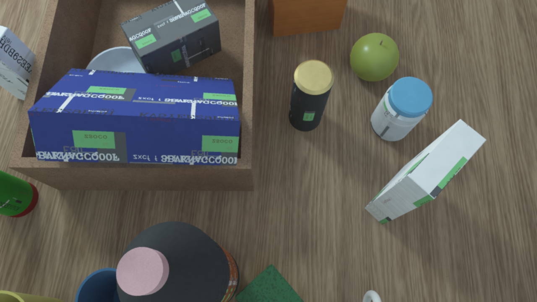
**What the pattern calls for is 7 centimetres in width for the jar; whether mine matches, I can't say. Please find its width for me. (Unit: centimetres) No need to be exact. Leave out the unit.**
6

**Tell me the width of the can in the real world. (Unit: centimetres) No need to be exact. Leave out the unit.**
5

